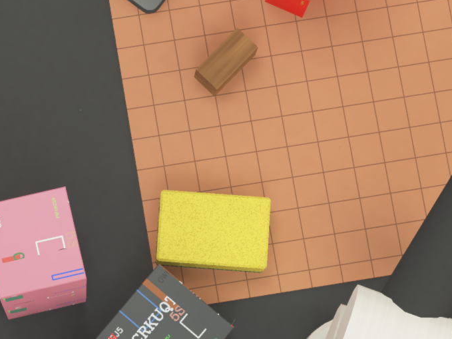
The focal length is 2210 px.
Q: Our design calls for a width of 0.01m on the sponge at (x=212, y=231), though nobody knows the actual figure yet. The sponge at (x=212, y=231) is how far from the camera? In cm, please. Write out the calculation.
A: Physical size ≈ 6.6 cm
Endpoints: (210, 268), (215, 194)
Size in the image = √((215 - 210)² + (268 - 194)²) = 74 px
Distance = focal length · physical size / size in the image = 2210 · 6.6 / 74 = 197.1 cm
